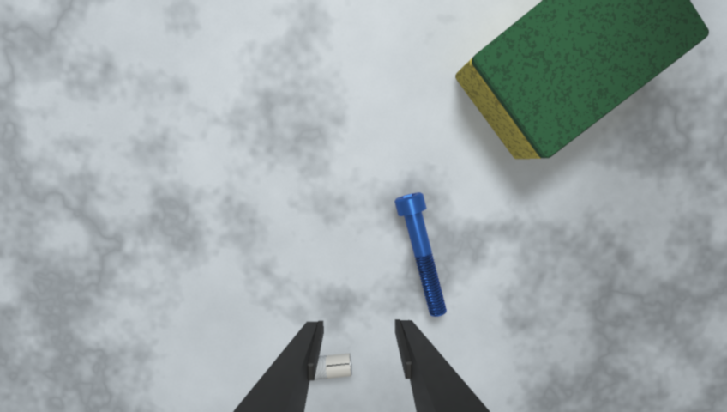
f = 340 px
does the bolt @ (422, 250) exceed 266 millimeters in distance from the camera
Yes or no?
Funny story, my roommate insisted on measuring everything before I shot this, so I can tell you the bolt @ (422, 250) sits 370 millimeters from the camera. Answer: Yes.
